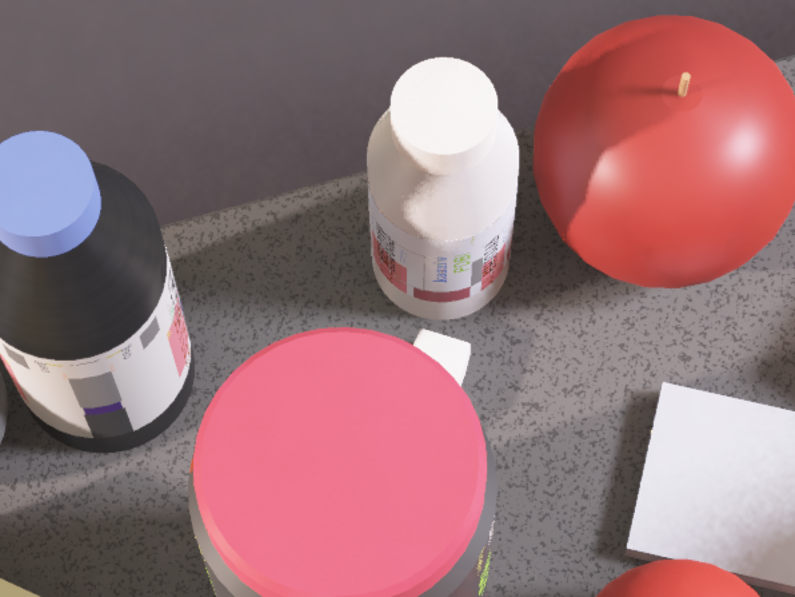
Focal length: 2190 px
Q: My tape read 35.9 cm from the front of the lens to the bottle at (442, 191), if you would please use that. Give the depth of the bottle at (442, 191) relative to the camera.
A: 35.9 cm
